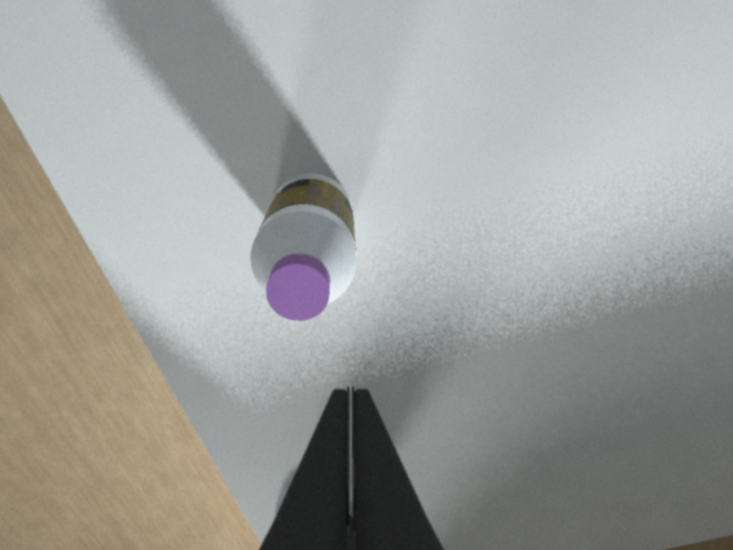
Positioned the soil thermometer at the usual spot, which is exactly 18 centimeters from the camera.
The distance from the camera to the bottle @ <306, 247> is 23.6 centimeters.
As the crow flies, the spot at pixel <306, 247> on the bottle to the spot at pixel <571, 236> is 21.4 centimeters.
